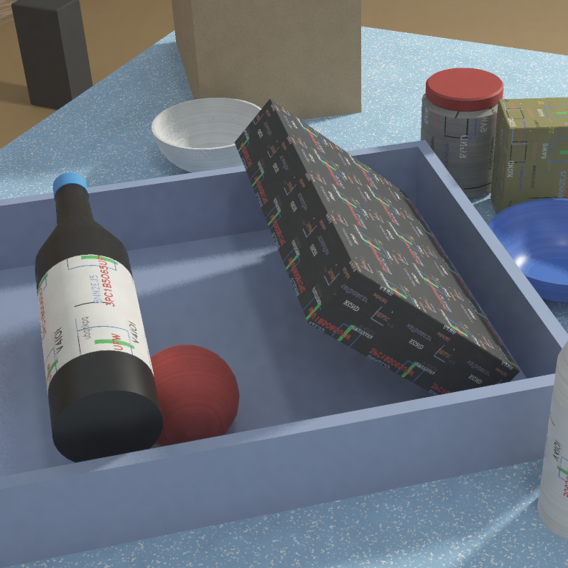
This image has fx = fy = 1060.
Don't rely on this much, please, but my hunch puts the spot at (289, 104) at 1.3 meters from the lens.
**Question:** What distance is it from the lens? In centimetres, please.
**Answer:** 131.1

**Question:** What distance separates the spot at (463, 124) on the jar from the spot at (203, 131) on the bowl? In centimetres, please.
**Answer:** 33.3

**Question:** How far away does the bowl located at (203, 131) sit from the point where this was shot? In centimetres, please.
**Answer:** 127.1

